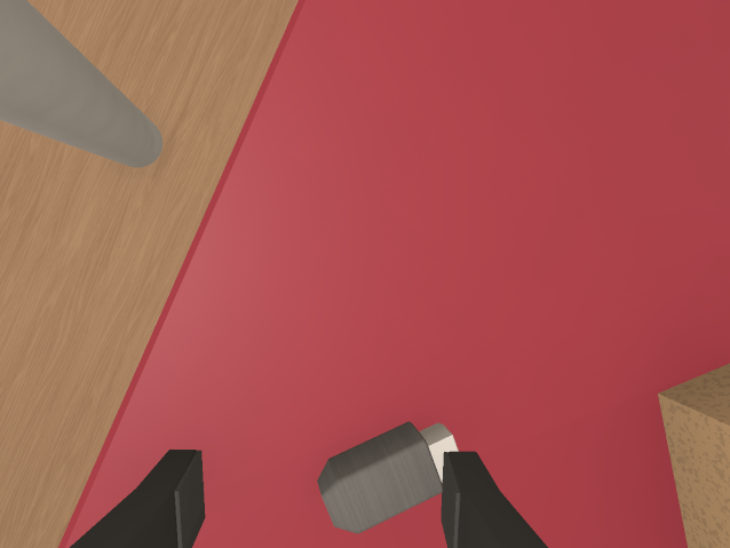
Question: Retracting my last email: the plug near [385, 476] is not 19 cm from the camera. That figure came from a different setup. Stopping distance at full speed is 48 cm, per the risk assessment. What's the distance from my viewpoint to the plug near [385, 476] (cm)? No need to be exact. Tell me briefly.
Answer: The camera sees the plug near [385, 476] at a depth of 16 cm.

